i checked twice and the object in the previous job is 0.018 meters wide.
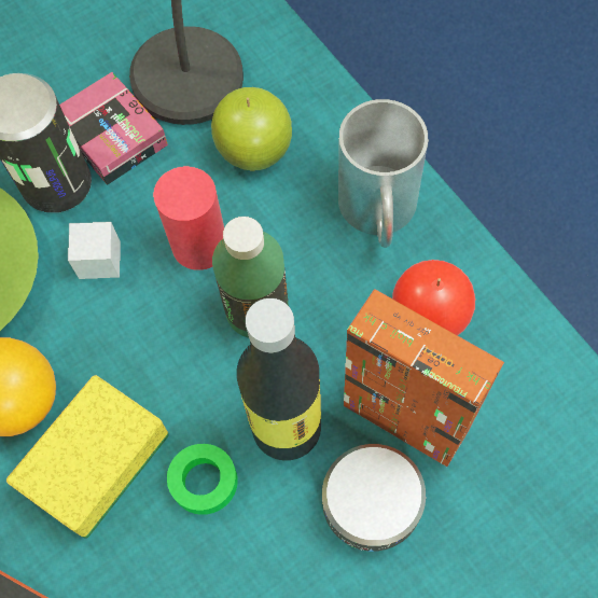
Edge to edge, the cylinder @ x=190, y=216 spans 0.048 meters.
